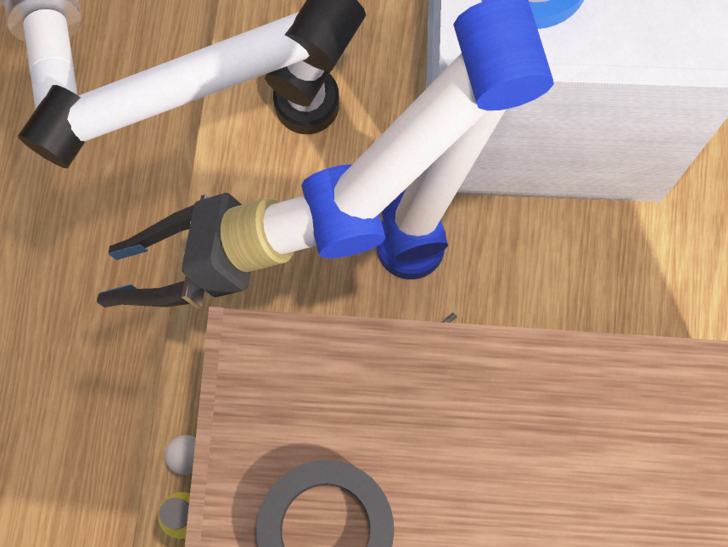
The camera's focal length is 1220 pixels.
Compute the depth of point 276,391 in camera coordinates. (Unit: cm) about 107.5 centimetres
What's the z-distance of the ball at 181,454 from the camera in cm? about 129.5 centimetres
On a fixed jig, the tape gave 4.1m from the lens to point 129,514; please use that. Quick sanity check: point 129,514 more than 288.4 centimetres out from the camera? yes
